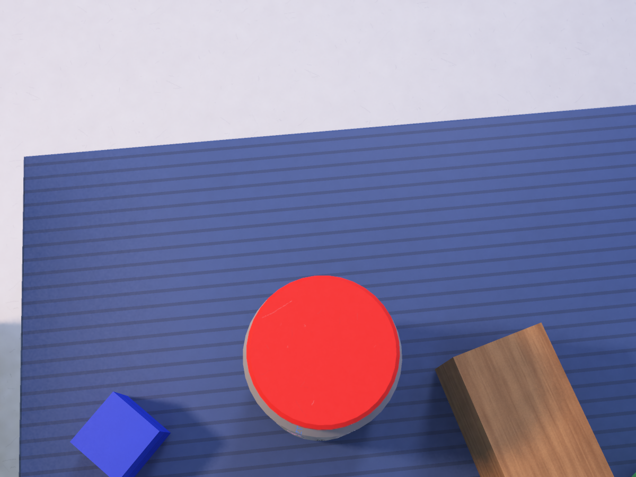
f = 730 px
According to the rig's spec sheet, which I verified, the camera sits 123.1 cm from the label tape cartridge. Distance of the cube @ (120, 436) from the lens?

around 45.1 cm

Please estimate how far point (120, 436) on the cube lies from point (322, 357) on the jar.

around 16.7 cm

